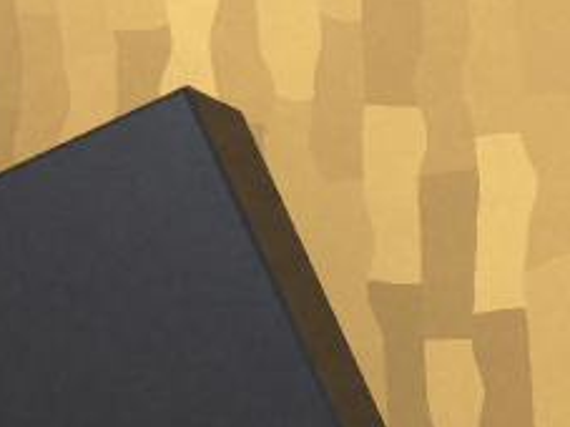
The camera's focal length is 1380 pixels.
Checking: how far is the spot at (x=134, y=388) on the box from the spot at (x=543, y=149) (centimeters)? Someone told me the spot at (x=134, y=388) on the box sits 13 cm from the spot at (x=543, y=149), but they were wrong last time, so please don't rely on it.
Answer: 11.6
